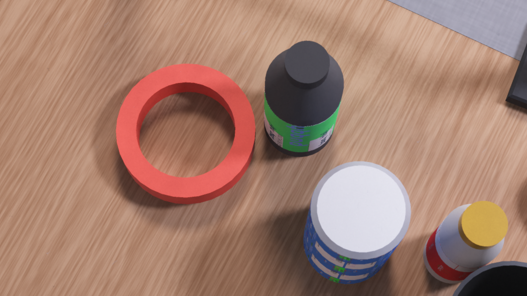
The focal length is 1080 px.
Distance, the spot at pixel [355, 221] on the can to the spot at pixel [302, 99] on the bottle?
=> 9.2 centimetres.
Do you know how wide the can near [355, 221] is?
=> 6.4 centimetres.
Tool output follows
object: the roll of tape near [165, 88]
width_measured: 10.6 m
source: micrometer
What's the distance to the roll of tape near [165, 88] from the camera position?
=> 83.7 centimetres.
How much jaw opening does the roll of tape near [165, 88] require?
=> It looks closer to 10.6 centimetres, so I'd double-check that 10.6 m.
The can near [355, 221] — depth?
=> 70.4 centimetres.
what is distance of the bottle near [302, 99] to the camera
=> 73.2 centimetres.
